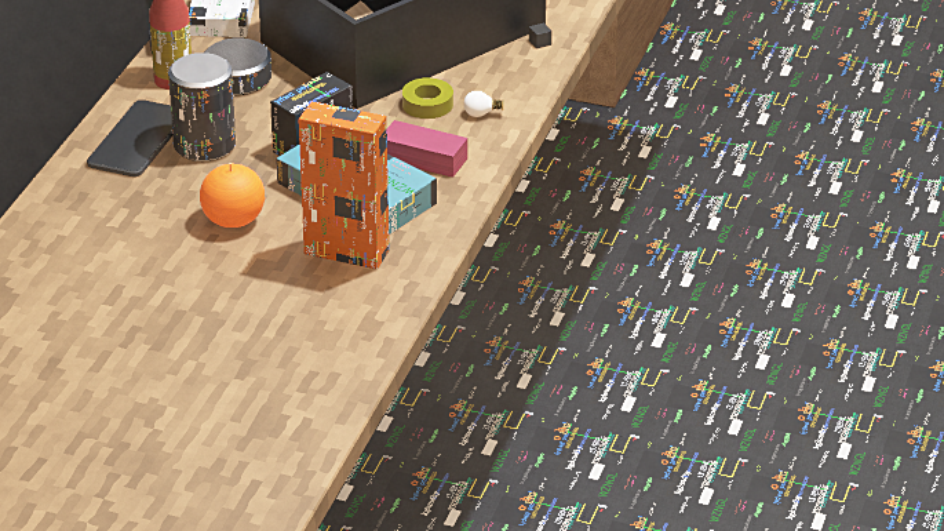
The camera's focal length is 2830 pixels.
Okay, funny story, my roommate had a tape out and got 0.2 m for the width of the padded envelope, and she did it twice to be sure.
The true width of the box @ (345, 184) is 0.1 m.
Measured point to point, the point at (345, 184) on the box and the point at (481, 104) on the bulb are 0.34 m apart.
